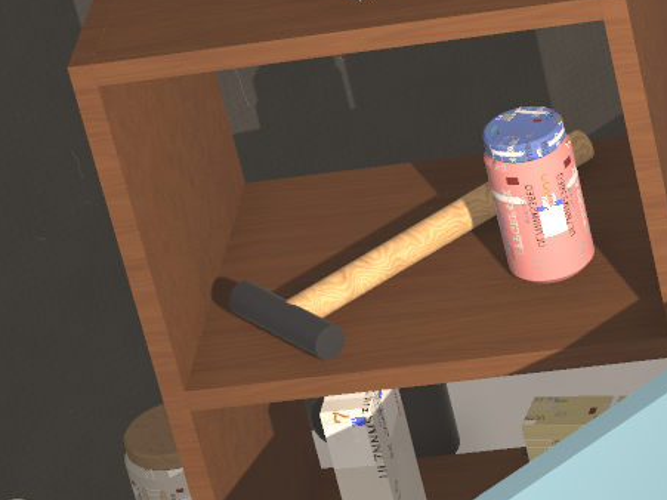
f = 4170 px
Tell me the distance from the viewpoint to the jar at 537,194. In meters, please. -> 3.02
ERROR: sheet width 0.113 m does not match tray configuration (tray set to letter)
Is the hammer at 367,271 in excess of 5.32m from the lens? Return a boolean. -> False
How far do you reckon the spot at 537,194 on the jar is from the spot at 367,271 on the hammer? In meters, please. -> 0.15
